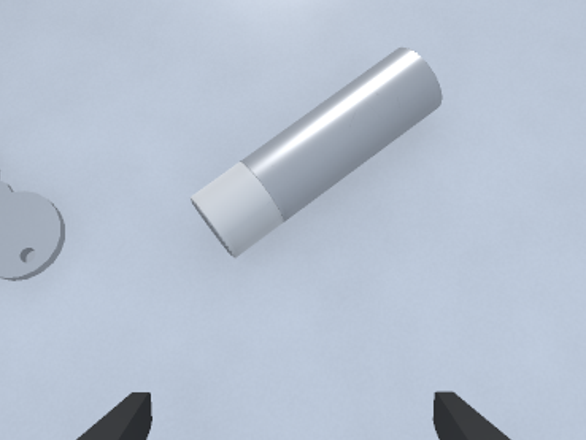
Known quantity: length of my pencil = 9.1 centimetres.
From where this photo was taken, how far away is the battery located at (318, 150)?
The depth of the battery located at (318, 150) is 14.1 centimetres.

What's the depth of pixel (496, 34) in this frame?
Seen from the camera, pixel (496, 34) lies at a depth of 16.9 centimetres.

